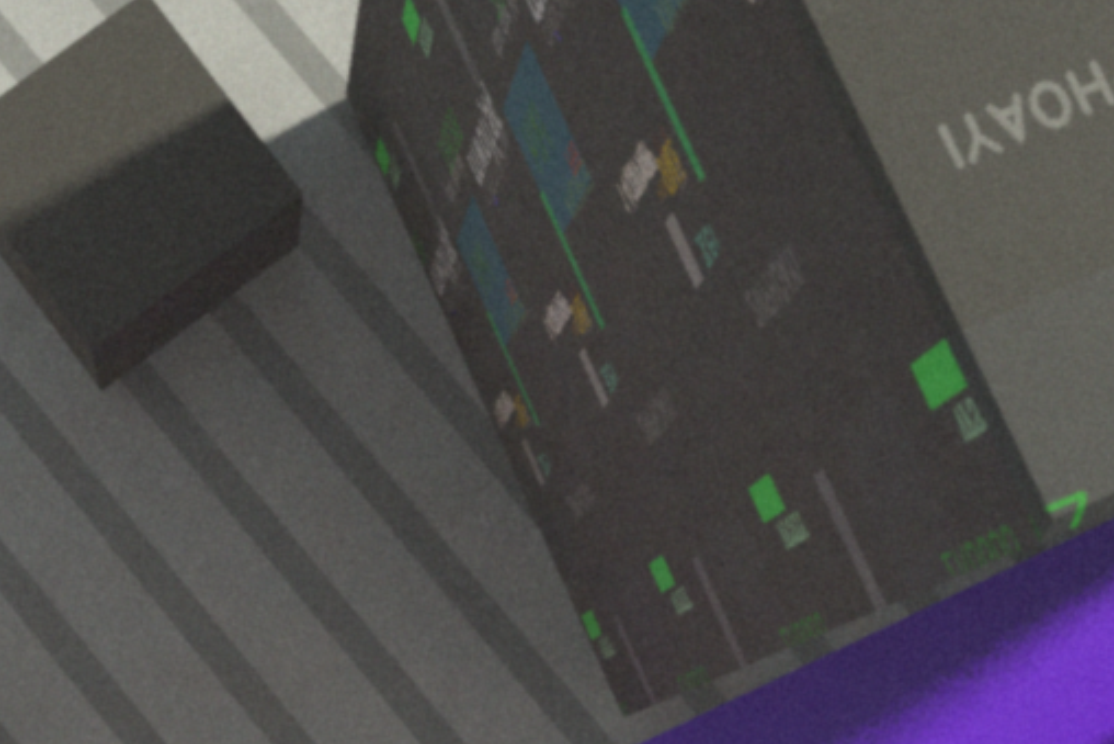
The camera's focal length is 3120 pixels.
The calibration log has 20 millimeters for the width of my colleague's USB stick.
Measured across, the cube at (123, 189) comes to 28 millimeters.
